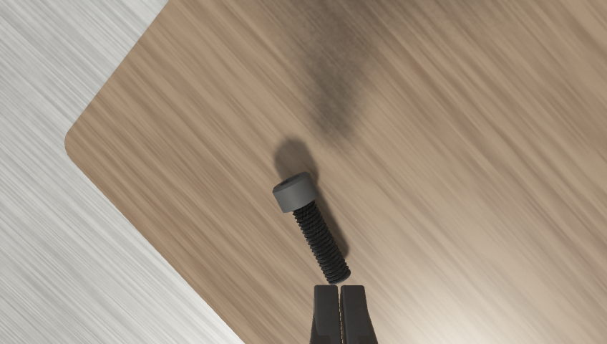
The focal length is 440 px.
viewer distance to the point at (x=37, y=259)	8.4 inches
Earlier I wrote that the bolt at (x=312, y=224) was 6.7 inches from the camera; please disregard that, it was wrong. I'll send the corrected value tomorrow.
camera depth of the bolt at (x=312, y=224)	6.3 inches
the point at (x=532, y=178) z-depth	5.9 inches
